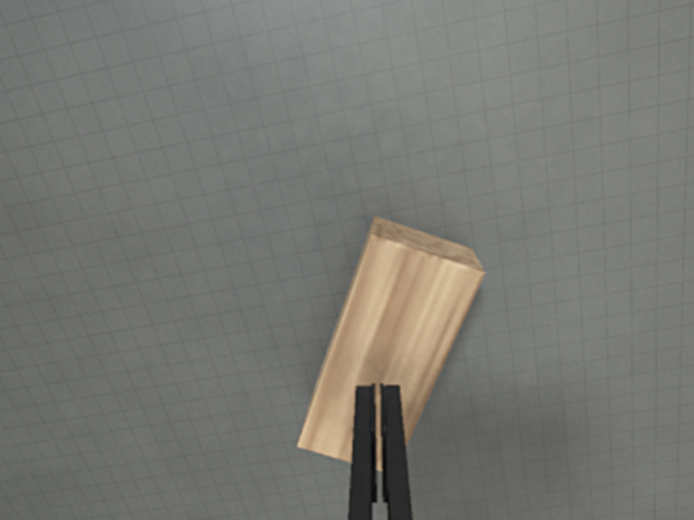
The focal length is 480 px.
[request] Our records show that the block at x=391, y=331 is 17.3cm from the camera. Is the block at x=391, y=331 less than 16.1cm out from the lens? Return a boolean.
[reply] False
